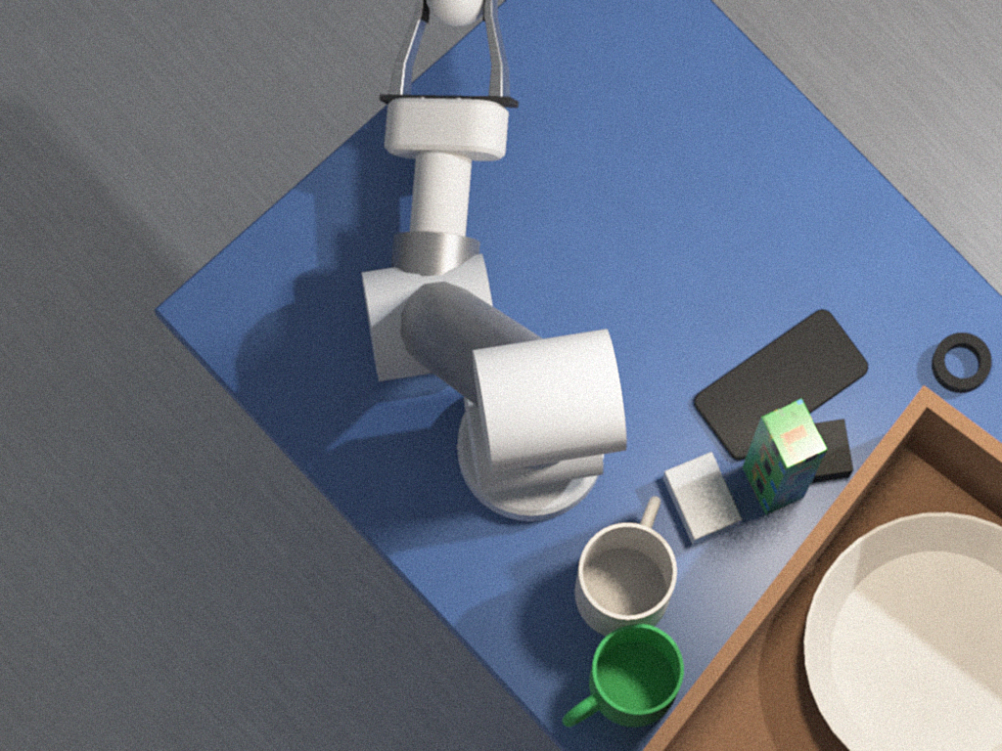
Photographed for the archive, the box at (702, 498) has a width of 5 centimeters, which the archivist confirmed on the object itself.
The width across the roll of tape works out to 5 centimeters.
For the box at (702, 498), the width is 5 centimeters.
